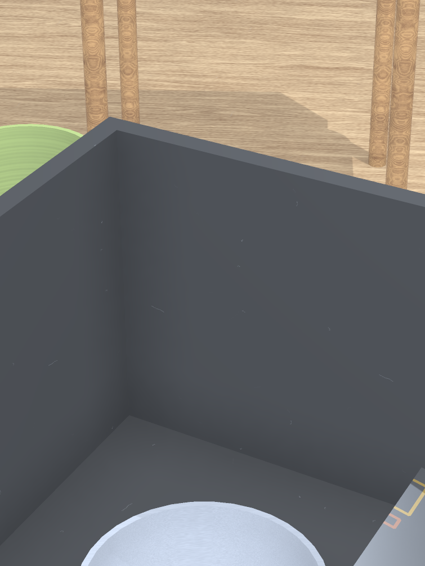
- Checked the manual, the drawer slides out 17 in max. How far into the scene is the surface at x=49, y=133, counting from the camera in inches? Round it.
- ~36 in.
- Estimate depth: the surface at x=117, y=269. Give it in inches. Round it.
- ~30 in.
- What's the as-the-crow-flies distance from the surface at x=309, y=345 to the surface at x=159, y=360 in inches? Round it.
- ~4 in.
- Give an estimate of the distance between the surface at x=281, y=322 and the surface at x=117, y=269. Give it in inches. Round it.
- ~3 in.
